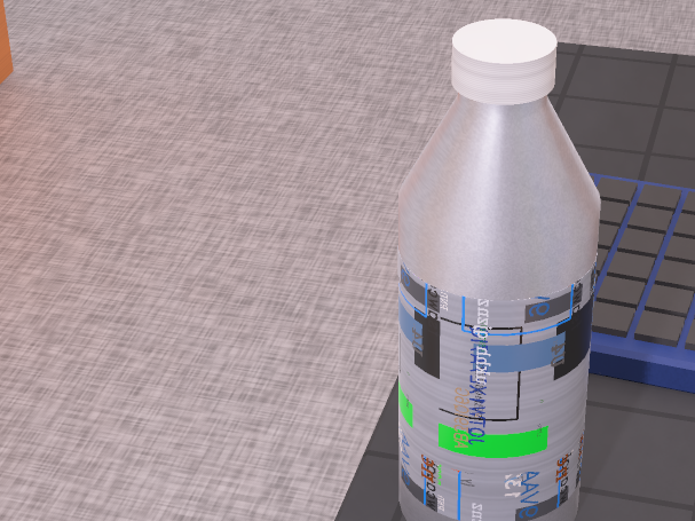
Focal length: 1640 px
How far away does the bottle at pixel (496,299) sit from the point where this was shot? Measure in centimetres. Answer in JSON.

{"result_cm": 48.3}

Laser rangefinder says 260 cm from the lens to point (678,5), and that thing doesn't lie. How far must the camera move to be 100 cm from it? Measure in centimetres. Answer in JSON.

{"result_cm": 160}

